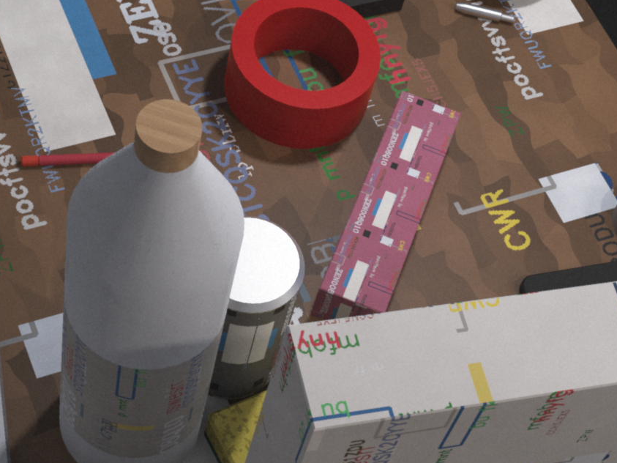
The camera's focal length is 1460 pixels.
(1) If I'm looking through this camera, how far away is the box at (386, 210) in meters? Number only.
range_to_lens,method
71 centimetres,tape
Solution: 0.71
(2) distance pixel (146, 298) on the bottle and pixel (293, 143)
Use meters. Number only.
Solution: 0.26
